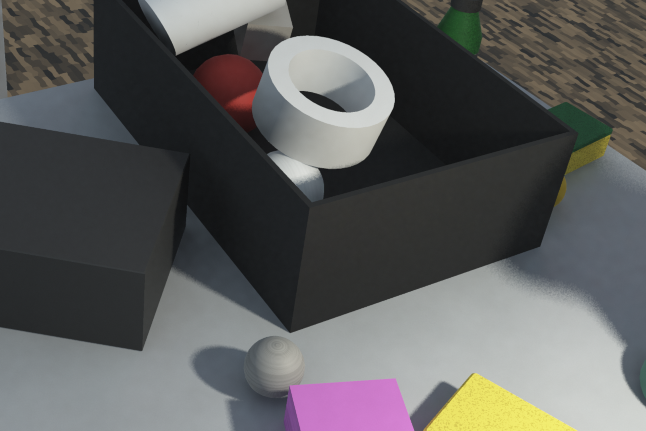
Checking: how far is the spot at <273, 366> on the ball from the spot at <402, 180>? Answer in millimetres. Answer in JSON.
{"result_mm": 165}

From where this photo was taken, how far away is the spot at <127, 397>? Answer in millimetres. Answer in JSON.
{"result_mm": 699}

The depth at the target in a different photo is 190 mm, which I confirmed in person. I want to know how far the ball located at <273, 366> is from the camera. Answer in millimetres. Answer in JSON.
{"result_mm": 690}

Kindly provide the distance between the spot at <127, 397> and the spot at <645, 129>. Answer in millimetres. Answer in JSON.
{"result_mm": 2257}

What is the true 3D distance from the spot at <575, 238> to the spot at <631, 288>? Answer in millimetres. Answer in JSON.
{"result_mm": 73}

